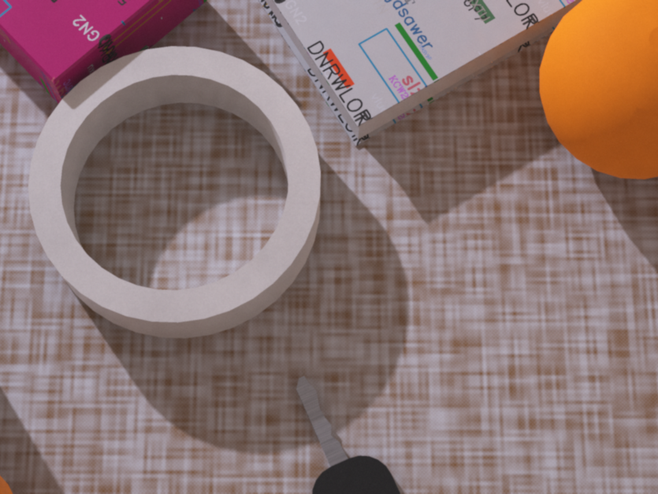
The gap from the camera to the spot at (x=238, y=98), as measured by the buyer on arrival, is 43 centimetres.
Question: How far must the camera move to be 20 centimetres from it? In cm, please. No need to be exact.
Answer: 23 centimetres.

